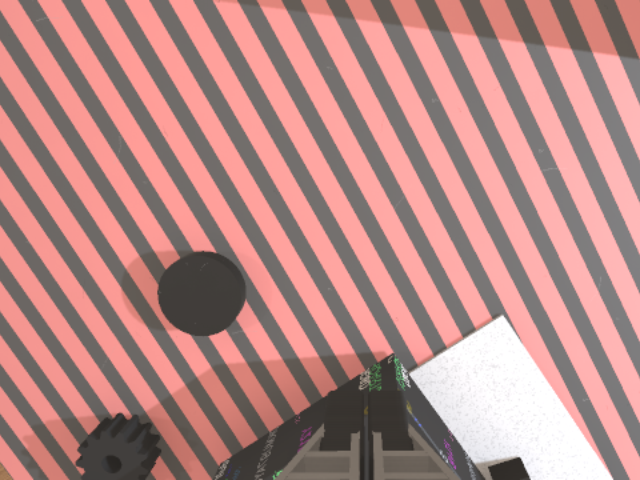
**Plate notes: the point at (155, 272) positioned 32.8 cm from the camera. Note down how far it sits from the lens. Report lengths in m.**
0.328 metres

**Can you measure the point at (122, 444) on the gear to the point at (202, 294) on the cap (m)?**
Around 0.112 metres

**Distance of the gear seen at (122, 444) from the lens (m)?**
Around 0.33 metres

